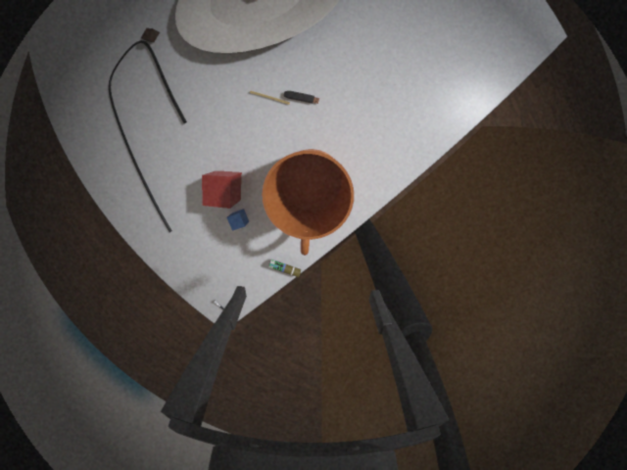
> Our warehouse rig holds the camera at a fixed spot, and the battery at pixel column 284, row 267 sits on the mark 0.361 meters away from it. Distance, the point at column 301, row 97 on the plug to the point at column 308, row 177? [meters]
0.119 meters
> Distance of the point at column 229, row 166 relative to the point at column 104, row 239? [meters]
1.941 meters
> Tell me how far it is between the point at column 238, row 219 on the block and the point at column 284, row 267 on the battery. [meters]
0.111 meters
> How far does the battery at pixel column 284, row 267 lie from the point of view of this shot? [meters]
0.361 meters
